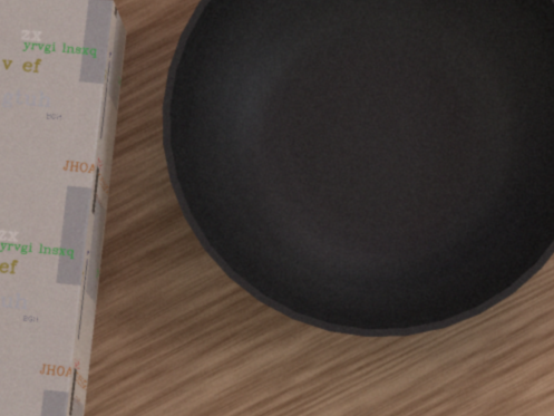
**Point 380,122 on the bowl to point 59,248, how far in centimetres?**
Roughly 14.6 centimeters in a straight line.

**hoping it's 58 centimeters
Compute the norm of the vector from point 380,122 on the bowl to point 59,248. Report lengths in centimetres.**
About 14.6 centimeters, straight-line.

